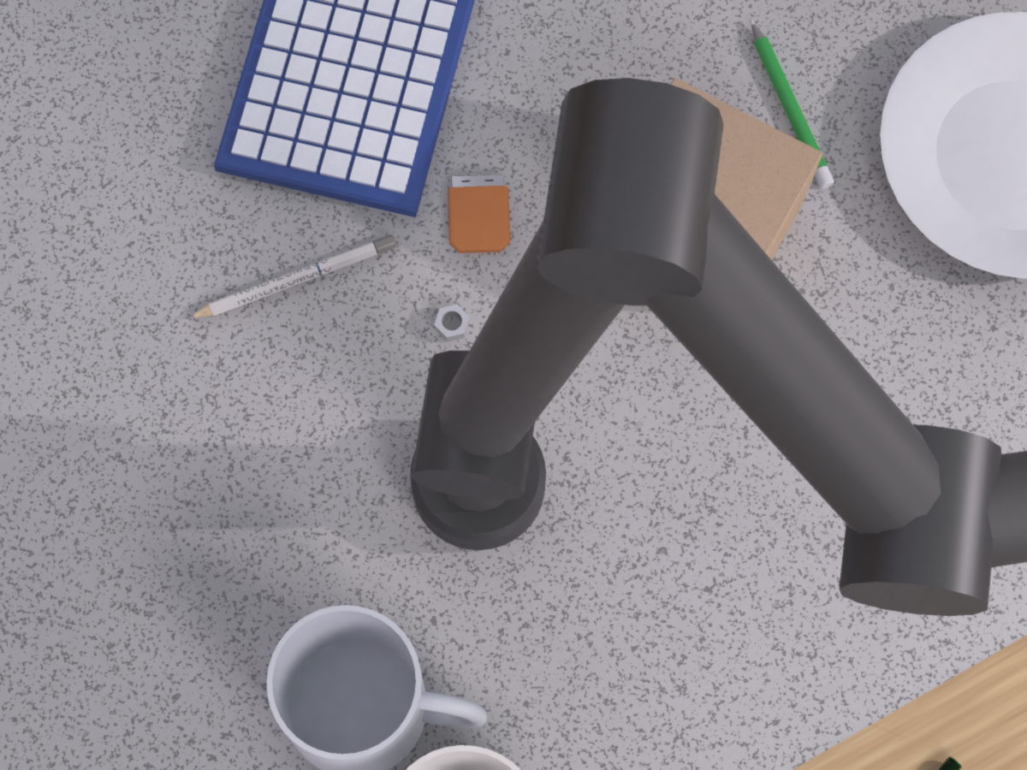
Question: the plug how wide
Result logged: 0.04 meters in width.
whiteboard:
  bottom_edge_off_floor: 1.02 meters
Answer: 0.04 meters

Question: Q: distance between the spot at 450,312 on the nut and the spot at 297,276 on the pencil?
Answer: 0.1 meters

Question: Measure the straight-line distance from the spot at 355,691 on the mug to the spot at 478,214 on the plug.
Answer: 0.33 meters

